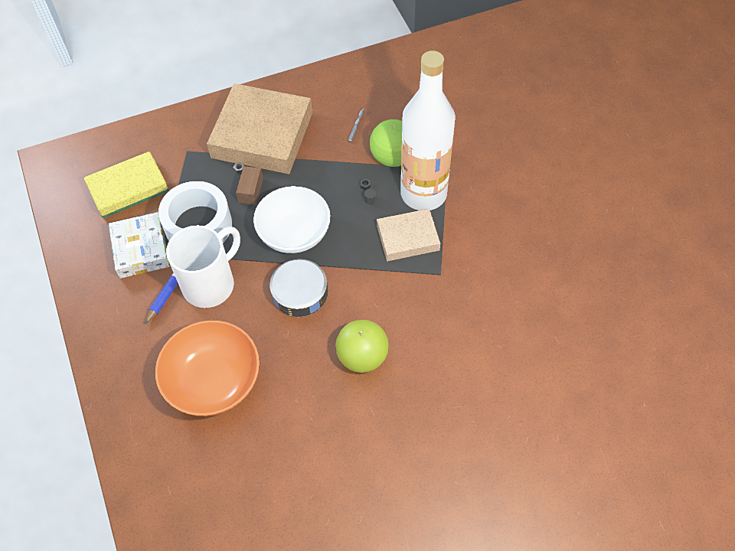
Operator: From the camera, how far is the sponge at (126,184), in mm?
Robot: about 1386 mm
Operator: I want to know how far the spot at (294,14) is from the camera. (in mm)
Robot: about 2699 mm
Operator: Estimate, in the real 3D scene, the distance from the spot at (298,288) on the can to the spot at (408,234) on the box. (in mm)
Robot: about 192 mm
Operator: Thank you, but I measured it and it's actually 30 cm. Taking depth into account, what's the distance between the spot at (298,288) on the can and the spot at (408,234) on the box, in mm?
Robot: 300 mm
